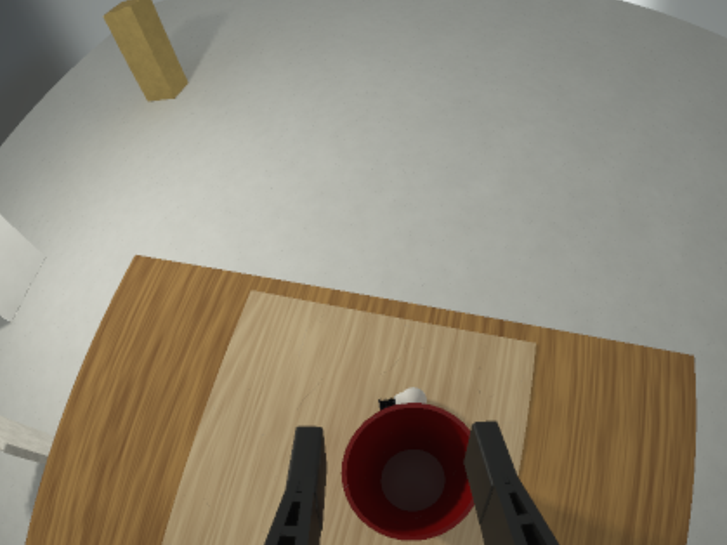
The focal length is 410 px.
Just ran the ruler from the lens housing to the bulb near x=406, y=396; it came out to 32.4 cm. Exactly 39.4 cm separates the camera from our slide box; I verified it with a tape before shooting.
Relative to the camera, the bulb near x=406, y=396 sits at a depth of 32.4 cm.
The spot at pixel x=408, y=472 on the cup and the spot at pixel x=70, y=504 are 36.8 cm apart.
